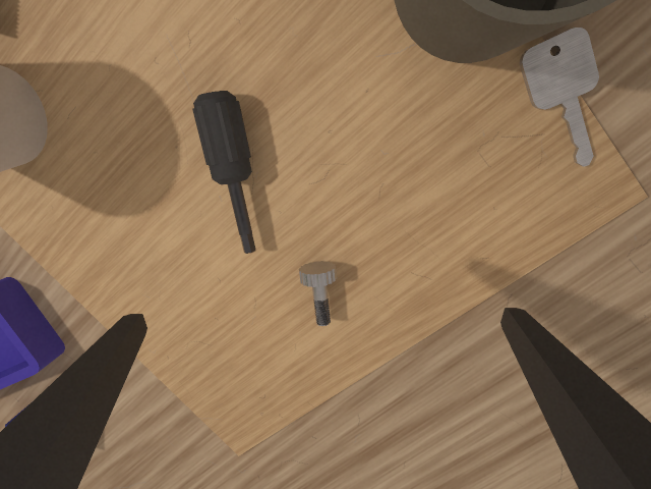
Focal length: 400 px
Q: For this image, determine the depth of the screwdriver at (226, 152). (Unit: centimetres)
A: 18.2 cm
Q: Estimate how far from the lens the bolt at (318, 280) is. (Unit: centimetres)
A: 19.7 cm
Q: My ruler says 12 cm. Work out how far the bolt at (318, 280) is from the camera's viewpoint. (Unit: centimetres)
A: 12 cm
